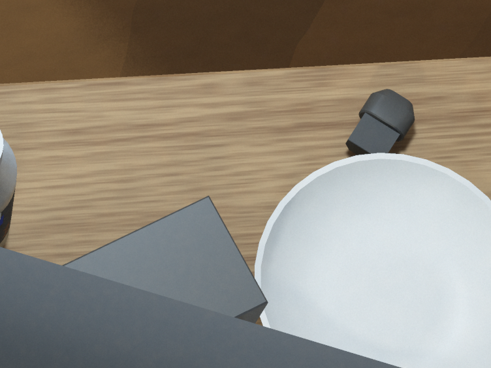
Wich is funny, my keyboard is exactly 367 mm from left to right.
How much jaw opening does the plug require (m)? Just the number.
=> 0.026
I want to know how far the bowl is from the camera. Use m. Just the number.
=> 0.972
